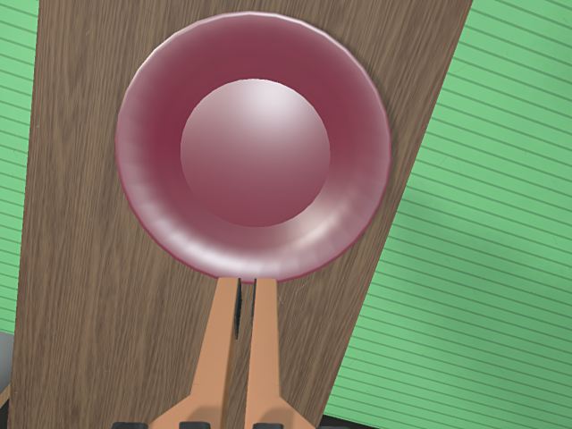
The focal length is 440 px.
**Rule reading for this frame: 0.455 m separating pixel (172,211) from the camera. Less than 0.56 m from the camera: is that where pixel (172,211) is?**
Yep.

